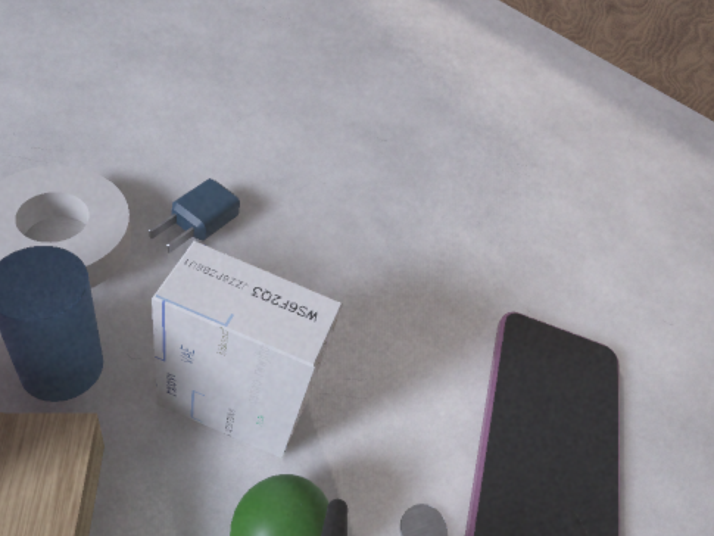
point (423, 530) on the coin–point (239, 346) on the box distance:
0.124 m
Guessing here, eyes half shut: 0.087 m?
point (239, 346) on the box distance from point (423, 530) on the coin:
0.124 m
